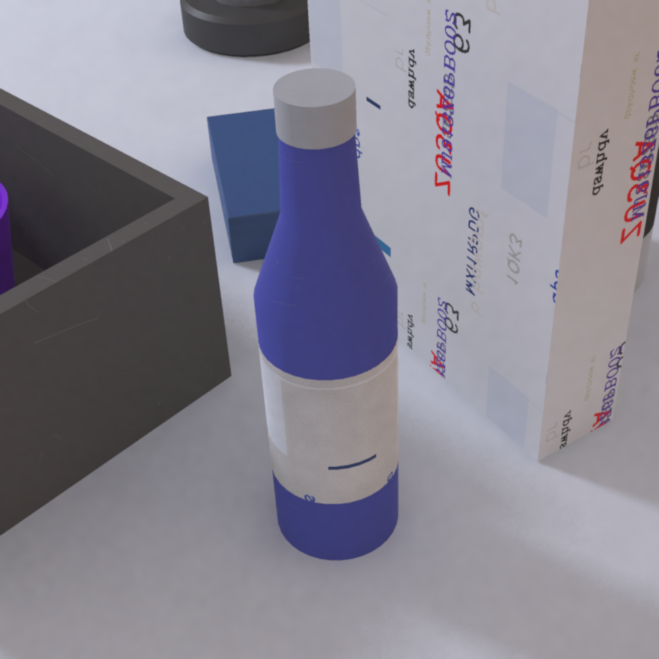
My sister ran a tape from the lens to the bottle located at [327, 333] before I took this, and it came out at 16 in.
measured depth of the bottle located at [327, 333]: 16 in
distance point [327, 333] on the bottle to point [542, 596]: 6.2 in
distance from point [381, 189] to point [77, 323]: 6.6 in
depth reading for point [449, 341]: 21.9 in
